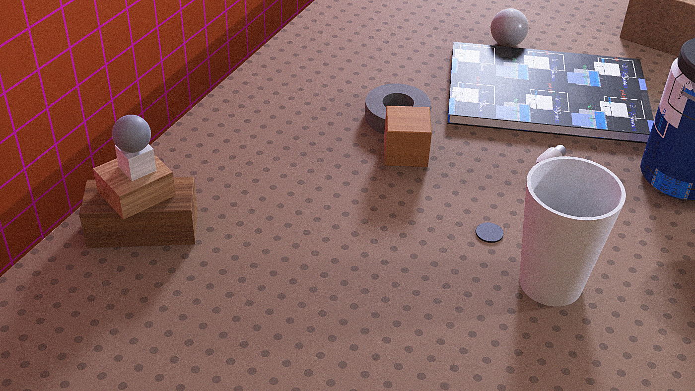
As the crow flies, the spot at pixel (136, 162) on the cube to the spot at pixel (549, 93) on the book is 45 centimetres.
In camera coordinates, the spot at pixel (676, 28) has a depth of 100 centimetres.
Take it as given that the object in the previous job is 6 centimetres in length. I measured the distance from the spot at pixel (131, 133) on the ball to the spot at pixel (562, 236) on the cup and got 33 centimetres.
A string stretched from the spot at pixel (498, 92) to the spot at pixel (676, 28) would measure 23 centimetres.
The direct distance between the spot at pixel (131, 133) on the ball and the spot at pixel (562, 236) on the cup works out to 33 centimetres.
